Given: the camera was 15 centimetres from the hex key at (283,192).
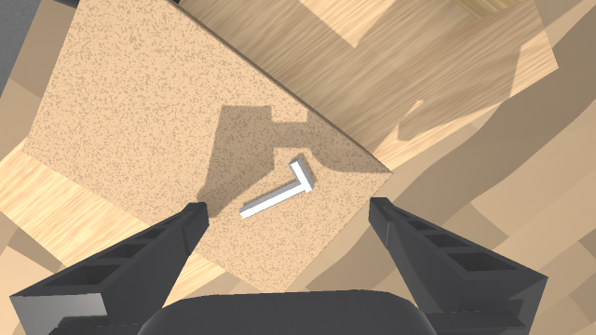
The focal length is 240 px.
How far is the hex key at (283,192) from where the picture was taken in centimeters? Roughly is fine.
15

